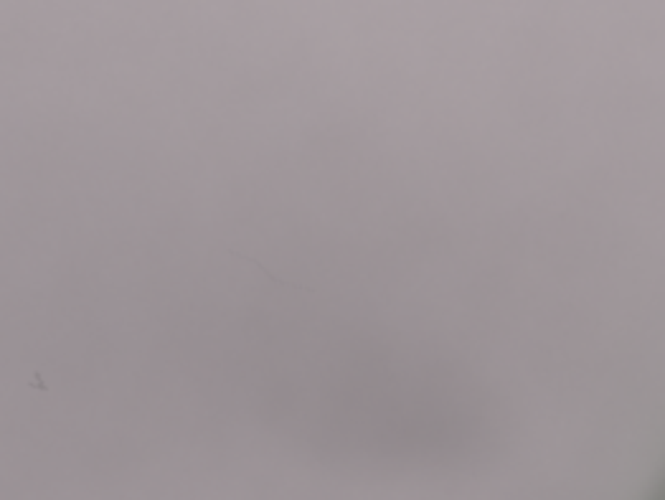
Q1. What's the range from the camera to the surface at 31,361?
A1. Approx. 14.9 cm

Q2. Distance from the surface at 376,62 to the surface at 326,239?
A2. Approx. 2.5 cm

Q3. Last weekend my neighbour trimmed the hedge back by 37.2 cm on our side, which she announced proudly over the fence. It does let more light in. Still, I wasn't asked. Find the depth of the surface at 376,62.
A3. Approx. 12.5 cm

